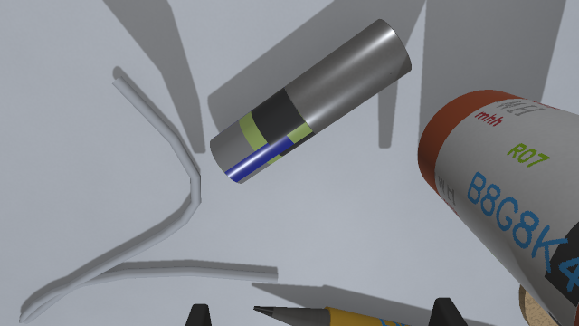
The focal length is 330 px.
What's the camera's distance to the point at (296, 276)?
roughly 14.5 centimetres
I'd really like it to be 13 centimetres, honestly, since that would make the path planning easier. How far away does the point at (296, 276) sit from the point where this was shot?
roughly 14.5 centimetres
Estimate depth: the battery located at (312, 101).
roughly 9.6 centimetres
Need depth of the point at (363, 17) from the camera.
roughly 10.4 centimetres
